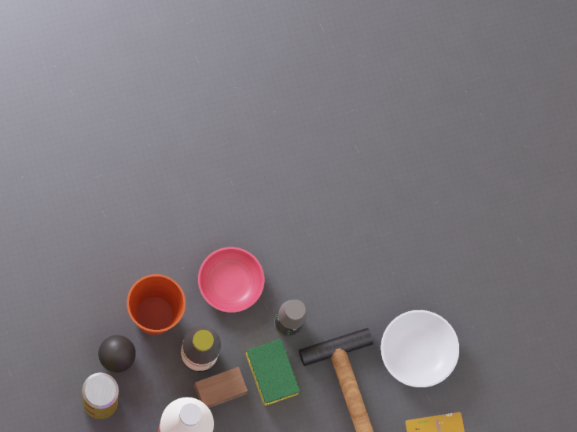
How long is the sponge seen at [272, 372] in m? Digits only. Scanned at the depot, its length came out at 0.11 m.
0.11

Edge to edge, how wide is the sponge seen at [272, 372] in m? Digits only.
0.07

